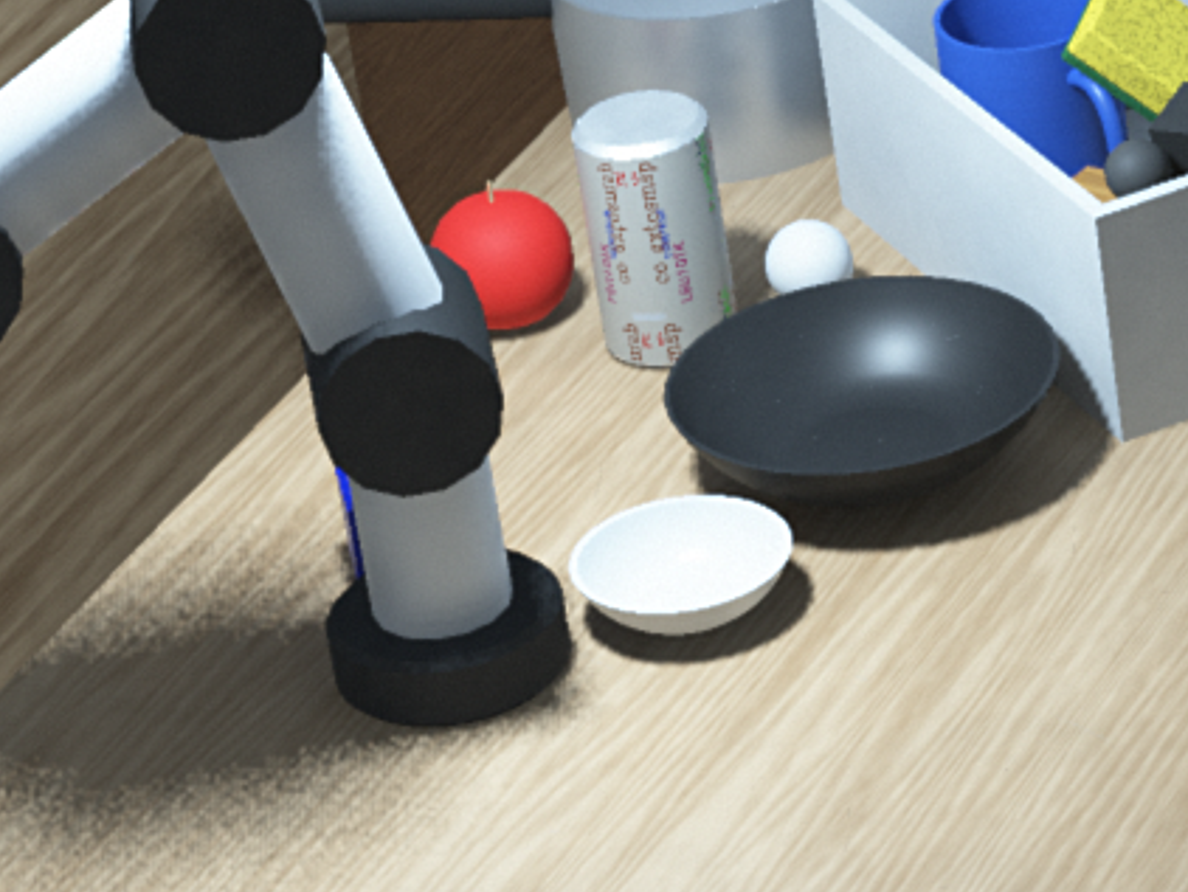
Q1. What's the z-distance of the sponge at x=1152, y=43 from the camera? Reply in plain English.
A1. Roughly 3.42 meters.

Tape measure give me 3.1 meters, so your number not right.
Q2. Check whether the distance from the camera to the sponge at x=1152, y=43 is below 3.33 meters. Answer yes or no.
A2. Yes.

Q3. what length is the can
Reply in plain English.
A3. 0.12 meters end to end.

